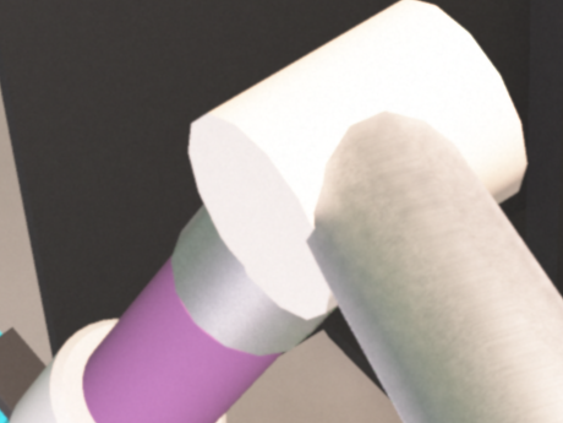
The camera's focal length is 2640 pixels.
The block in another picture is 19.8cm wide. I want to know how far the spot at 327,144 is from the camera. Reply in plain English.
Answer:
Approximately 67cm.
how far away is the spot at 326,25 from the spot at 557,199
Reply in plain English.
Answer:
Close to 20.7cm.
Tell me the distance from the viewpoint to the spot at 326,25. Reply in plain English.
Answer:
It's 115.7cm away.
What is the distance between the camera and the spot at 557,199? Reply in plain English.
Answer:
Its depth is about 131cm.
